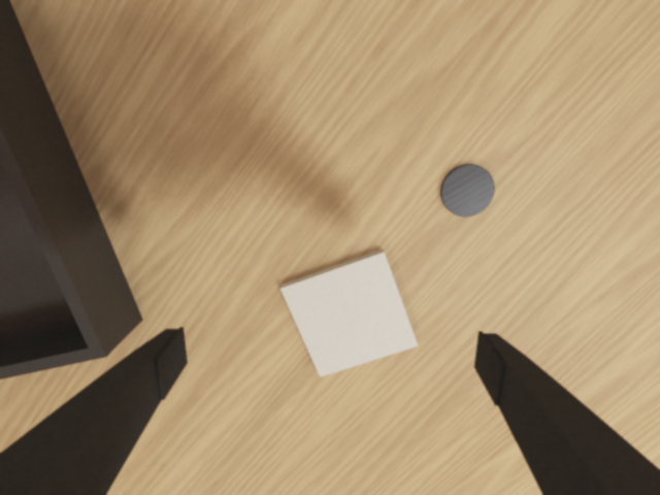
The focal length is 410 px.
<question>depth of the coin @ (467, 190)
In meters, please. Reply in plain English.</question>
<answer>Approximately 0.166 m.</answer>
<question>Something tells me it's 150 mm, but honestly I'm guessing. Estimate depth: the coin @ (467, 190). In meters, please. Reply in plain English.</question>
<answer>Around 0.166 m.</answer>
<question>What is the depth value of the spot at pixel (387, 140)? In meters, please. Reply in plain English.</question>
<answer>About 0.163 m.</answer>
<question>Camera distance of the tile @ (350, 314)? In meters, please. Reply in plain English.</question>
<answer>Roughly 0.18 m from the viewpoint.</answer>
